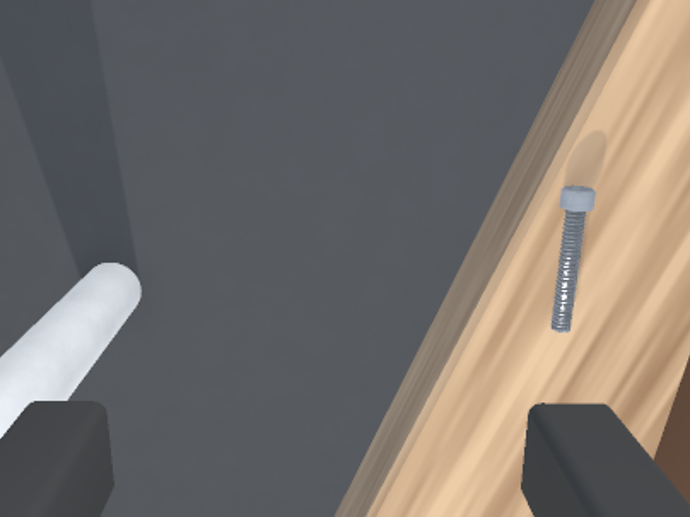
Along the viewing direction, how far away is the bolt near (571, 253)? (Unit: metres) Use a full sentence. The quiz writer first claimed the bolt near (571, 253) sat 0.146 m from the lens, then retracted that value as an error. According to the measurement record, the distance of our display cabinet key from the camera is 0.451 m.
The distance from the camera to the bolt near (571, 253) is 0.159 m.

